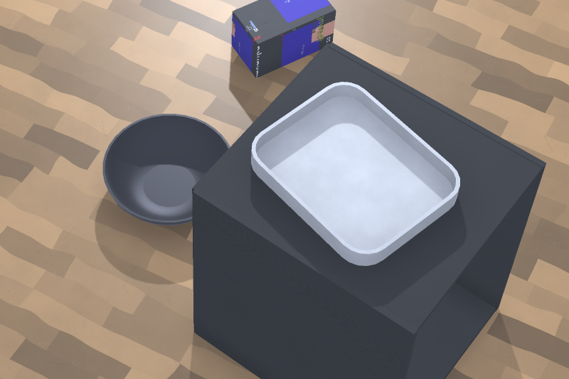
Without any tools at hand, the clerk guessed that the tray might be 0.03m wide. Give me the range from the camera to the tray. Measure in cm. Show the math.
True span ≈ 19.2 cm
Edge pixels: (292, 110), (418, 232)
Span in the image = √((418 − 292)² + (232 − 110)²) = 175 px
Focal length ≈ 1440 px
Distance from the camera = focal length × true span ÷ span in the image = 1440 × 19.2 ÷ 175 = 158.0 cm
